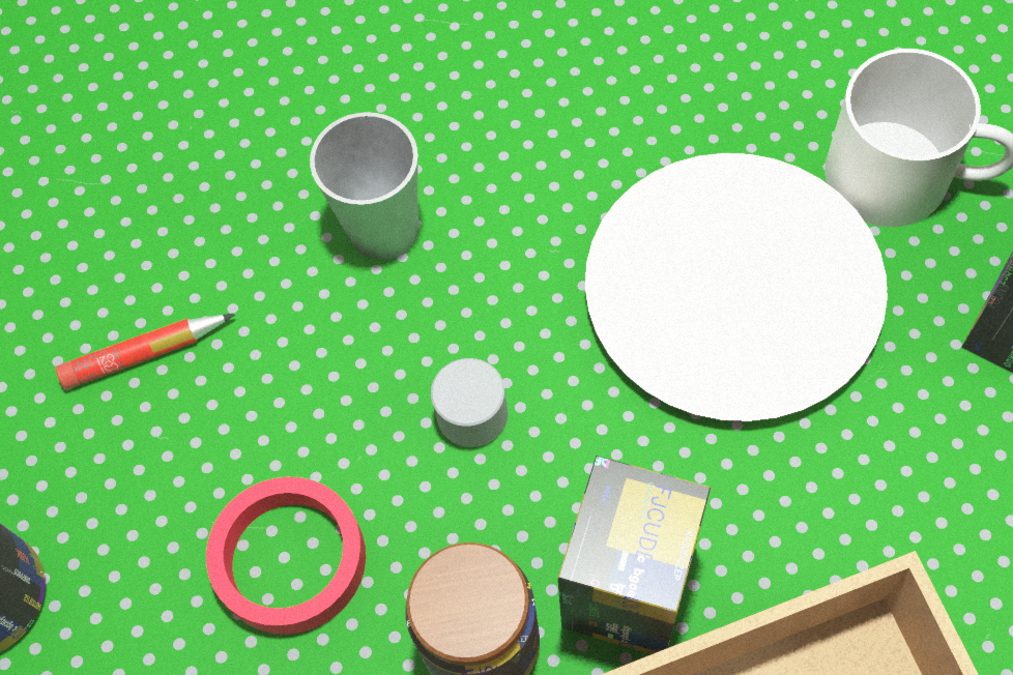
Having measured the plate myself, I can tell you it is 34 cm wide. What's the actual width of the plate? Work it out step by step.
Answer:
Physical size ≈ 34.0 cm, as given
Answer: 34.0 cm
